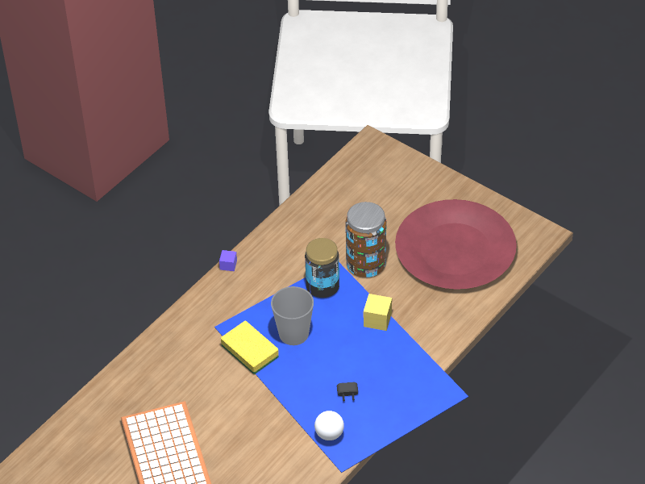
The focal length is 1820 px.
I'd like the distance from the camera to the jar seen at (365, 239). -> 3.7 m
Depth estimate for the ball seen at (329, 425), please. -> 3.48 m
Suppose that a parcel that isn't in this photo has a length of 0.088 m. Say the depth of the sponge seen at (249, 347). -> 3.64 m
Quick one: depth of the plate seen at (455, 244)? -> 3.85 m
